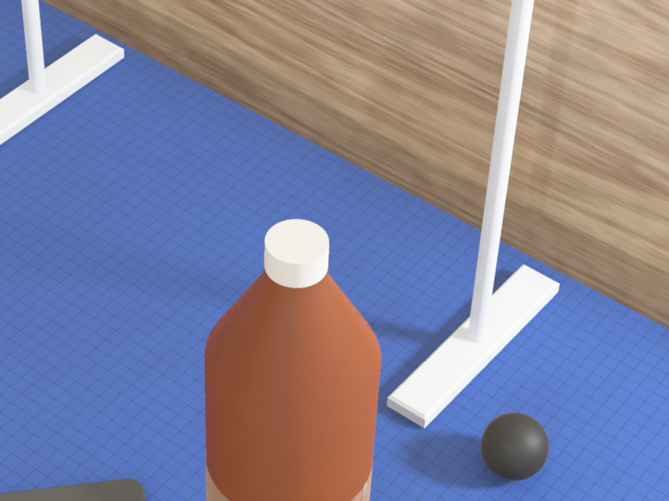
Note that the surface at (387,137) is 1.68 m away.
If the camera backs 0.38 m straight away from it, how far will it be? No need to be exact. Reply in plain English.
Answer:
Going by the figure you gave, it's 2.06 m.
